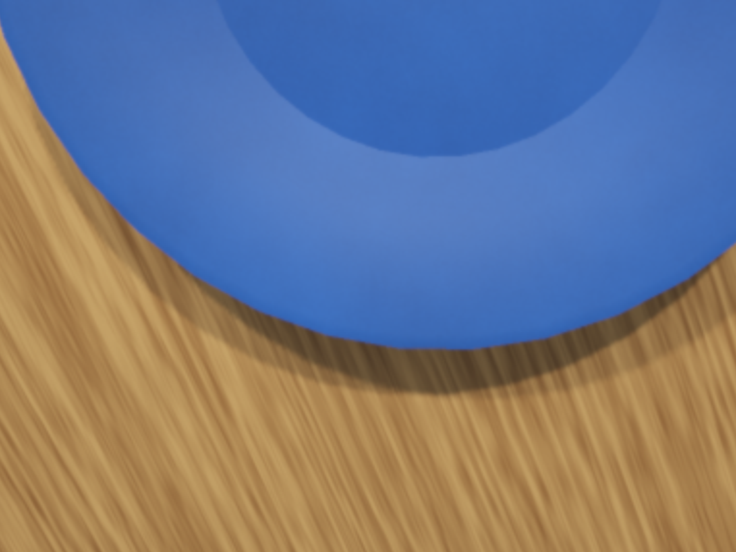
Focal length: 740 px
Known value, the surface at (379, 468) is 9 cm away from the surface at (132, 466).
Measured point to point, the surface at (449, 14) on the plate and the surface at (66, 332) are 16.9 cm apart.
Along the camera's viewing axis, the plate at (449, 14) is 21.1 cm out.
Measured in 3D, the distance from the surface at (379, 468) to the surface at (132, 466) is 9 cm.
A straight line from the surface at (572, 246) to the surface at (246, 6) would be 12 cm long.
